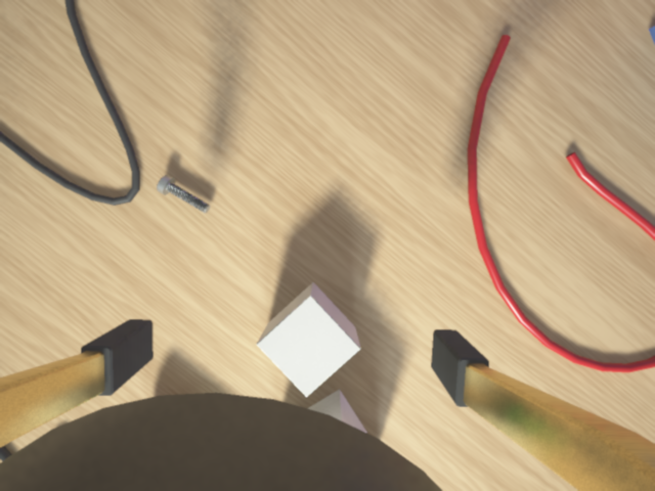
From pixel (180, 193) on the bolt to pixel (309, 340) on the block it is 9 centimeters.
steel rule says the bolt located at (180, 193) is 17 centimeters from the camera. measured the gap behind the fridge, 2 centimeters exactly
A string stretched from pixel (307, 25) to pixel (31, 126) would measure 14 centimeters.
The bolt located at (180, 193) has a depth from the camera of 17 centimeters.
